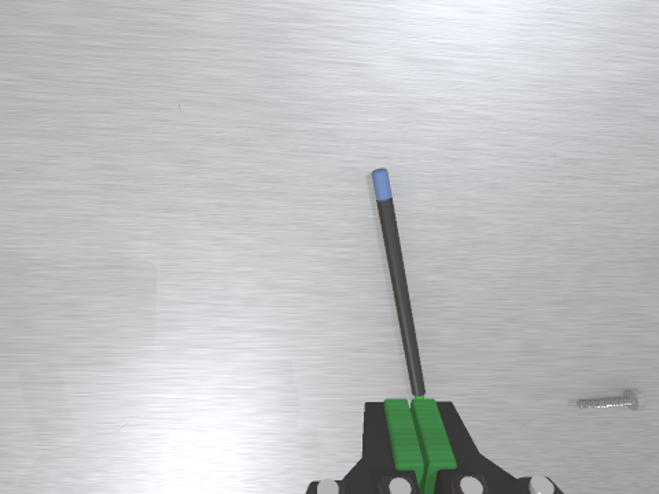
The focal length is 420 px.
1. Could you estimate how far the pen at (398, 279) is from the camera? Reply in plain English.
About 8.1 inches.
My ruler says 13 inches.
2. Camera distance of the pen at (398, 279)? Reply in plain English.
13 inches from the camera.
